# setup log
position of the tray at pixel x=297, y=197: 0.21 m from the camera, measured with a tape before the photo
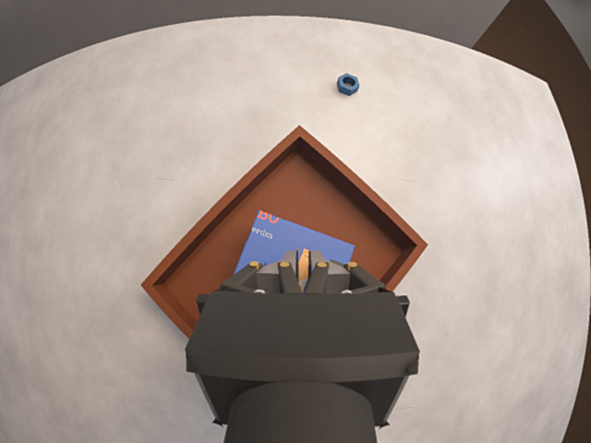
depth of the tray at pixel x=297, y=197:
0.21 m
